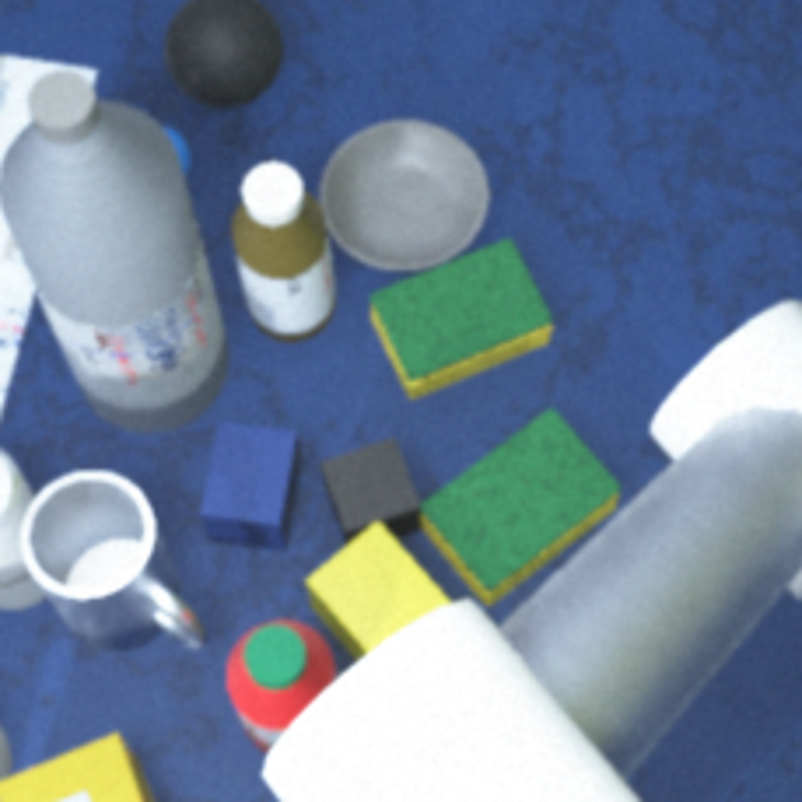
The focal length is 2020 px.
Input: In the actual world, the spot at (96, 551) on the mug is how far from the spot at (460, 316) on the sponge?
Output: 243 mm
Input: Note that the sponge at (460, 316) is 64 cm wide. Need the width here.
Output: That 64 cm doesn't fit this picture. I'd estimate 64 mm.
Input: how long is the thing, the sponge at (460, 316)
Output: 93 mm
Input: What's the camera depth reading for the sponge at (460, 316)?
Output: 1161 mm
